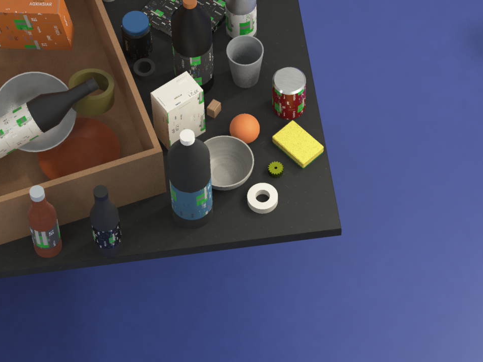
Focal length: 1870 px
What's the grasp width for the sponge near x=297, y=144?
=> 7 cm.
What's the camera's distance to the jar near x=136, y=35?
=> 420 cm.
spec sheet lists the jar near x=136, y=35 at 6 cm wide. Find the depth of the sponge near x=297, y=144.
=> 377 cm.
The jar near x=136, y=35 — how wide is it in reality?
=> 6 cm.
